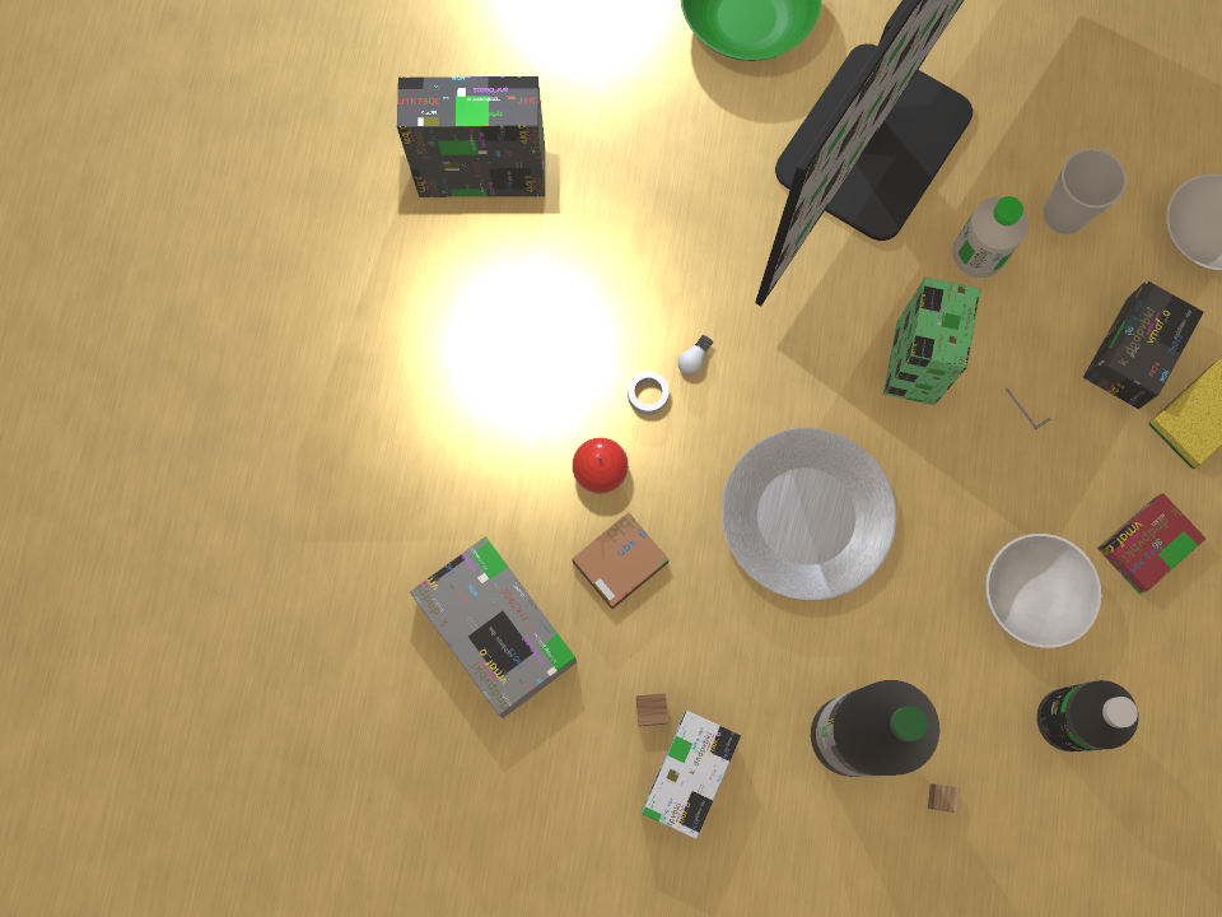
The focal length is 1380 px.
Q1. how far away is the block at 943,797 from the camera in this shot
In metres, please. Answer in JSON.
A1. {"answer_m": 1.48}

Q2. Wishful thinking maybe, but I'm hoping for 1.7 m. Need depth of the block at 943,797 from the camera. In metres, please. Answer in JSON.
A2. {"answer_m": 1.48}

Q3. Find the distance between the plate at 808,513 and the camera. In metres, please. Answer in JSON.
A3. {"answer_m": 1.58}

